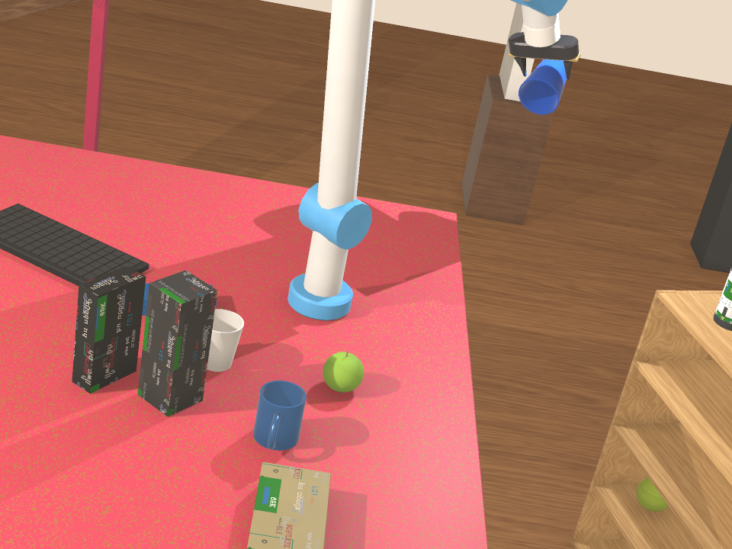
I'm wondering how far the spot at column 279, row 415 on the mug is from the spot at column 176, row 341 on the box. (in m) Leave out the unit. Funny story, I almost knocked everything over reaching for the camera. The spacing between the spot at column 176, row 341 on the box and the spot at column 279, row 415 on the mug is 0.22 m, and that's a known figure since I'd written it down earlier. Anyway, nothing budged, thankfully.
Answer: 0.22
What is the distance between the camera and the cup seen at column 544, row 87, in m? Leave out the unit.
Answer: 2.94
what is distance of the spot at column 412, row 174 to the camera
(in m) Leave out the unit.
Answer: 5.64
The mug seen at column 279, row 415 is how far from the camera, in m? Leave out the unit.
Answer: 2.12
